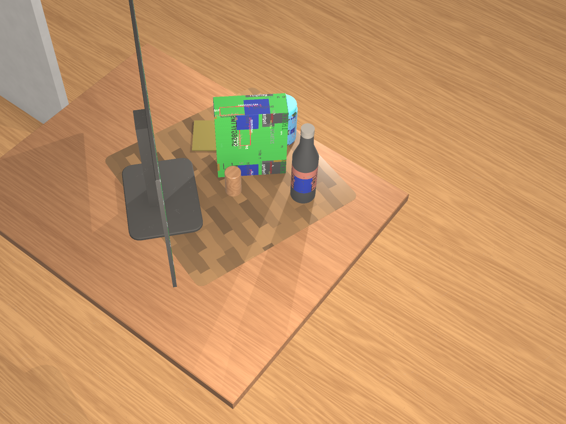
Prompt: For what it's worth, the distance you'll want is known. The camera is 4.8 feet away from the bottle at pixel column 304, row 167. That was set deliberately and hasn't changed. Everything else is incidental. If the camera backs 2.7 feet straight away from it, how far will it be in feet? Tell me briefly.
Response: That comes to 7.5 feet.

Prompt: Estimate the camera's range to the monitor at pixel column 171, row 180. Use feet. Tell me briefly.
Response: The depth is 5.1 feet.

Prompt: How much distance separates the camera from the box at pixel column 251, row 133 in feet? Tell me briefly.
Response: Depth: 4.9 feet.

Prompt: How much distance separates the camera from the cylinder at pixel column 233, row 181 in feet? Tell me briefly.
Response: 5 feet from the camera.

